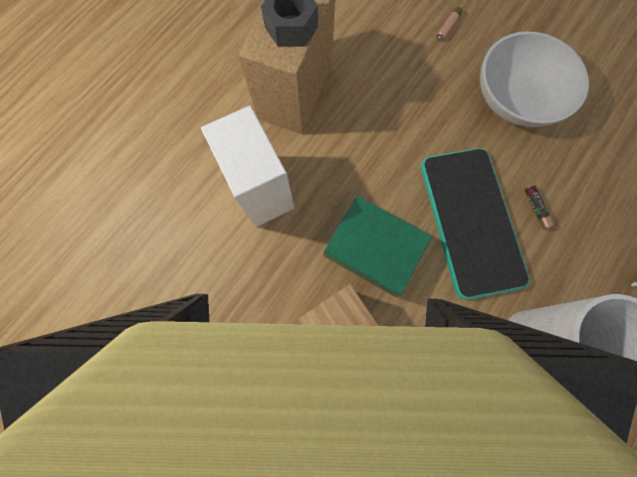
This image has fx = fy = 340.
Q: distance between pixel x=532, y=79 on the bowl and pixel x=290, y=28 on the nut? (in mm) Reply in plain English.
Measured in 3D, the distance from pixel x=532, y=79 on the bowl to pixel x=290, y=28 on the nut is 284 mm.
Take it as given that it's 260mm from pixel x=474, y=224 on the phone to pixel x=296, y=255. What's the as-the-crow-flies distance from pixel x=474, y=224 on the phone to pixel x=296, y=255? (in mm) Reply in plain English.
The 3D distance between pixel x=474, y=224 on the phone and pixel x=296, y=255 comes to 260 mm.
